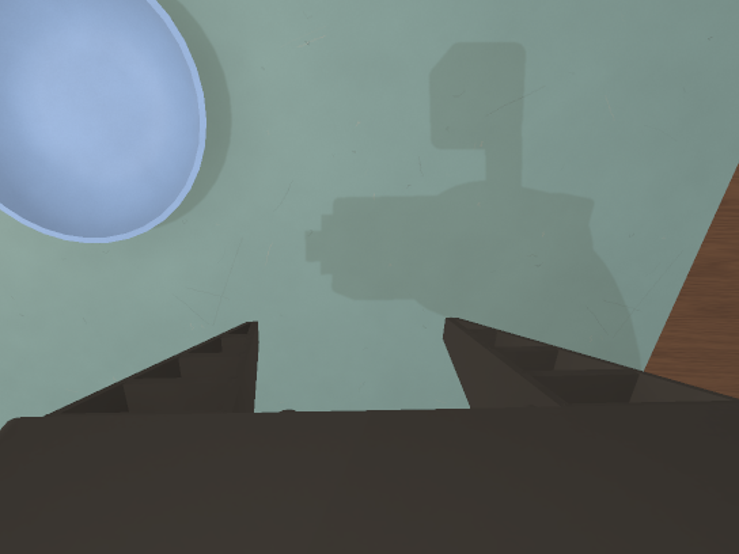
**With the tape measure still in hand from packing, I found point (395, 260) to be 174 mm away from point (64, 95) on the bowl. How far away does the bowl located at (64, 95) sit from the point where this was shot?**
173 mm

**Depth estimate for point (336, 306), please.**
240 mm

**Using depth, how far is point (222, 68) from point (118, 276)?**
118 mm

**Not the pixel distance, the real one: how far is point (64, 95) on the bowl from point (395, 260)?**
174 mm

